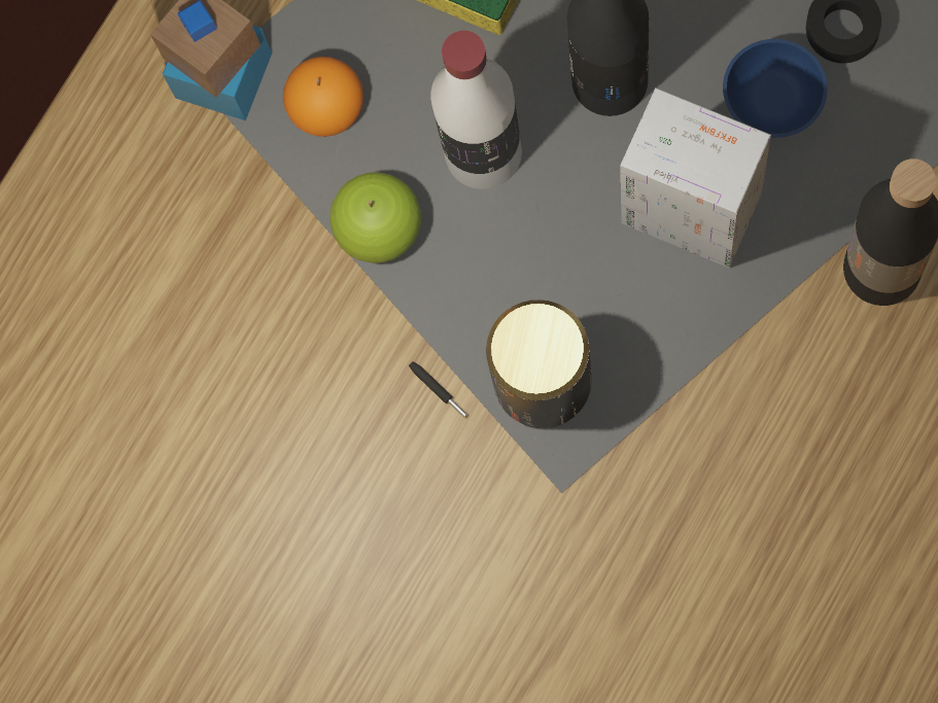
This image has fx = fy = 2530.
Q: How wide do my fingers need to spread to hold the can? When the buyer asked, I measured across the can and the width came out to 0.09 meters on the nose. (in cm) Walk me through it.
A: Actual size = 9.0 cm (as stated)
So the width is 9.0 cm.
